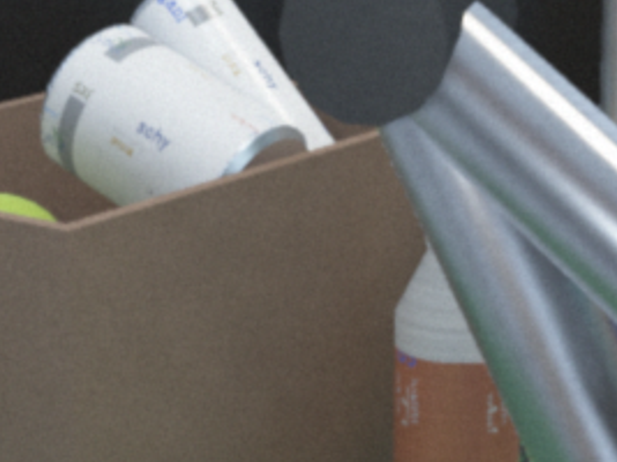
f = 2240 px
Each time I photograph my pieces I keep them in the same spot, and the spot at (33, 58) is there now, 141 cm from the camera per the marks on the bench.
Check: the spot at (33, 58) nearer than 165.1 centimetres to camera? Yes
